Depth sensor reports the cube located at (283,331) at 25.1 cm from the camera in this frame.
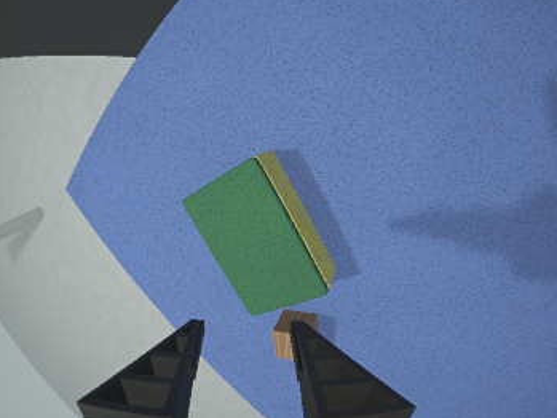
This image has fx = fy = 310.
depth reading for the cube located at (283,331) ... 25.1 cm
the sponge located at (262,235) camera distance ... 21.8 cm
